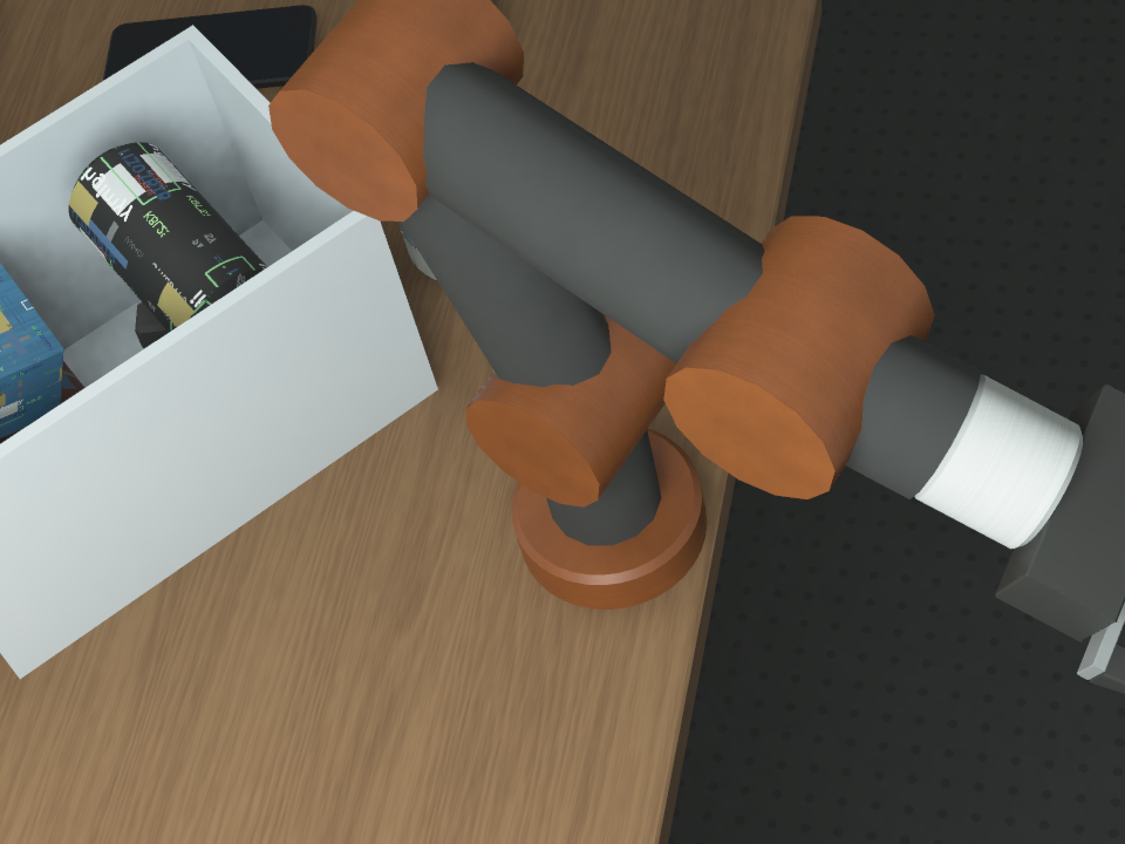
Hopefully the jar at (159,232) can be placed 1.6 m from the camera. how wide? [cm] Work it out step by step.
Depth: about 126.9 cm
Endpoints: (115, 271), (201, 195)
Size in pixels = sqrt((201 - 115)^2 + (271 - 195)^2) = 115 px
Focal length: about 2220 px
Physical size = depth * size in pixels / focal length = 126.9 * 115 / 2220 = 6.6 cm
